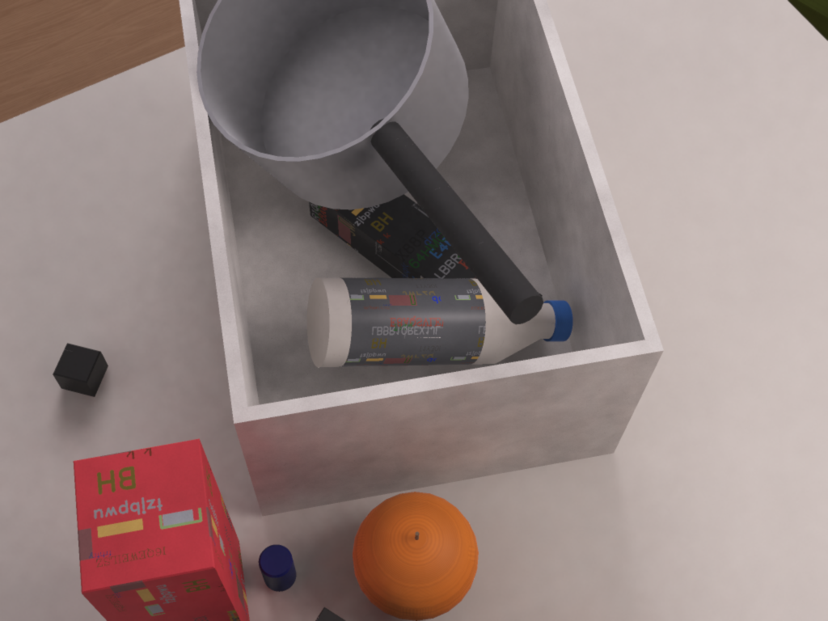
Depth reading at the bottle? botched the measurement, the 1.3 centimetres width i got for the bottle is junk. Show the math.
True size ≈ 5.9 cm
Edge pixels: (440, 278), (440, 364)
Apparent size = 364 - 278 = 86 px
Focal length ≈ 1130 px
Depth = focal length · true size / apparent size = 1130 · 5.9 / 86 = 77.5 cm
